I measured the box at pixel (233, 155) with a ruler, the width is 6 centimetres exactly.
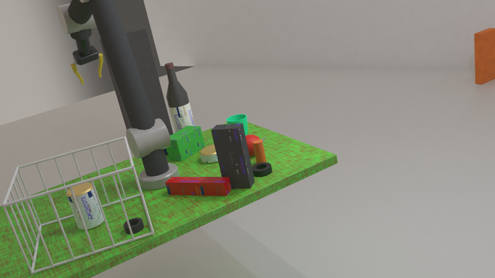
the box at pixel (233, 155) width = 6 centimetres
